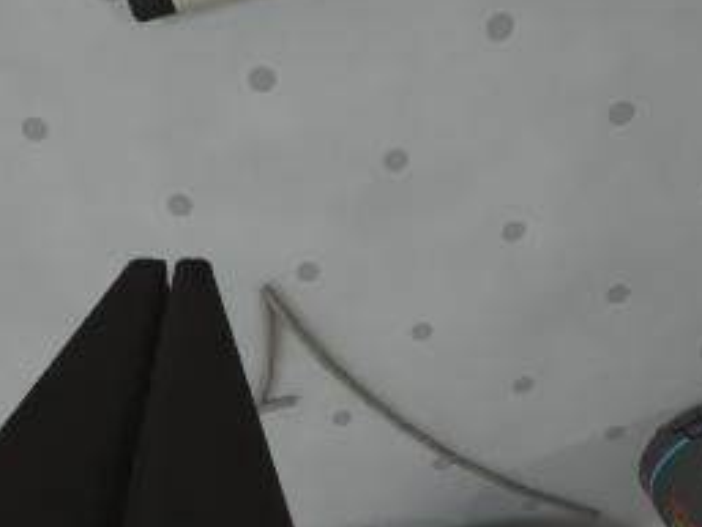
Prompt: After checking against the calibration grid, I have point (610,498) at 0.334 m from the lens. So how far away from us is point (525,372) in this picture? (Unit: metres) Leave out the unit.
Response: 0.287

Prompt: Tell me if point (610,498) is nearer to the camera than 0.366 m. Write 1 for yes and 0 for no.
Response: 1

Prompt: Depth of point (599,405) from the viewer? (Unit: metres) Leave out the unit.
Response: 0.301

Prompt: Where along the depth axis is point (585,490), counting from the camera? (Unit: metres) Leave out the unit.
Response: 0.329

